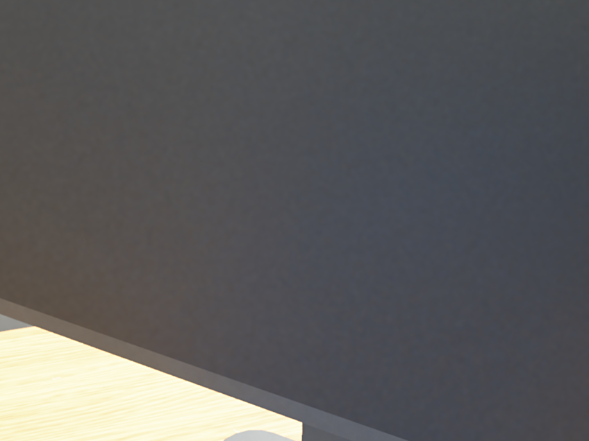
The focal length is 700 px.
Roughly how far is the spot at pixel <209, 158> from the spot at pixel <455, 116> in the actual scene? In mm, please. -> I get 88 mm.
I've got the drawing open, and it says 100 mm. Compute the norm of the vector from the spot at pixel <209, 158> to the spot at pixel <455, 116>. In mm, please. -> The stated value is 100 mm.
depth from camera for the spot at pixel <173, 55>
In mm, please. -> The depth is 259 mm.
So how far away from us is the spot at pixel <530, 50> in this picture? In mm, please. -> That's 202 mm.
